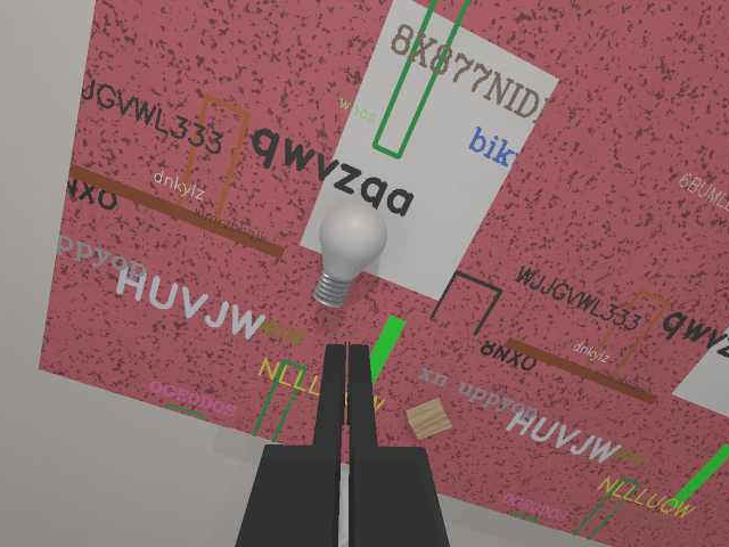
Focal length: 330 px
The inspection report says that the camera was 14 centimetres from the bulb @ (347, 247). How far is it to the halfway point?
7 centimetres
